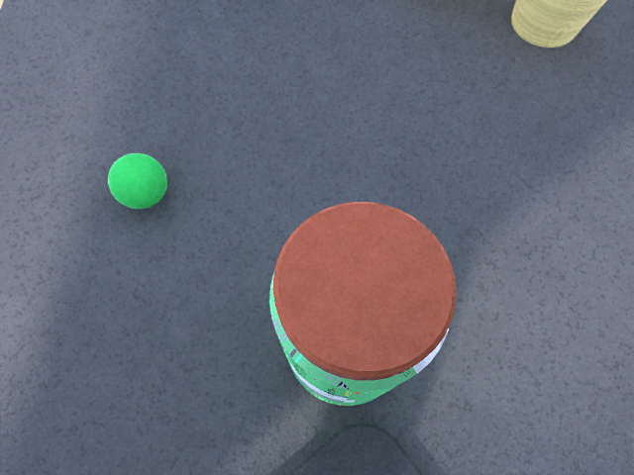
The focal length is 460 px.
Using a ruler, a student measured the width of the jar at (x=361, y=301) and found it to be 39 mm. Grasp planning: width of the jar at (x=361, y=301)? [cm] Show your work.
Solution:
Real size ≈ 3.9 cm (your figure)
No estimate is needed, so the answer is 3.9 cm.
